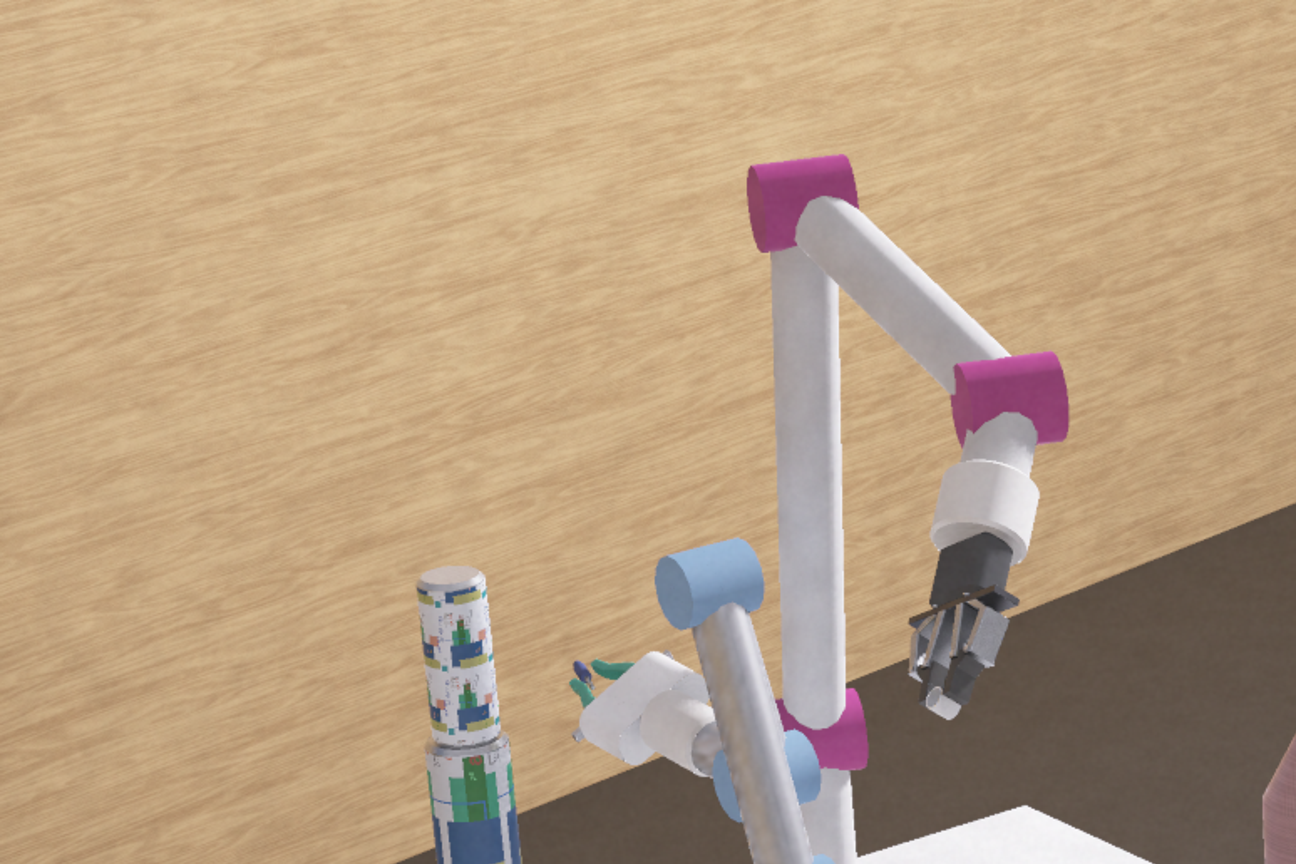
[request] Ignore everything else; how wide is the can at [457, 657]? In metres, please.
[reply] Approximately 0.05 m
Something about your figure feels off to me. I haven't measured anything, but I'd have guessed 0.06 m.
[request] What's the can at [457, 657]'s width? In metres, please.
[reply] Approximately 0.05 m
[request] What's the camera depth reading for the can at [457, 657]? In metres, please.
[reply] Approximately 3.42 m
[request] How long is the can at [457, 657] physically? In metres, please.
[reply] Approximately 0.14 m
